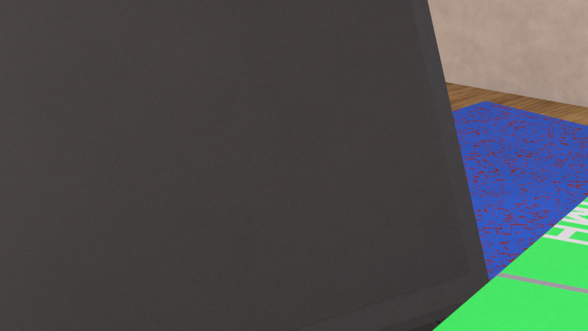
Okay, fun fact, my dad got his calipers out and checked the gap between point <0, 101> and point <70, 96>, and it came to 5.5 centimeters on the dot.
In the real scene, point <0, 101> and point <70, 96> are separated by 5.5 centimeters, point to point.
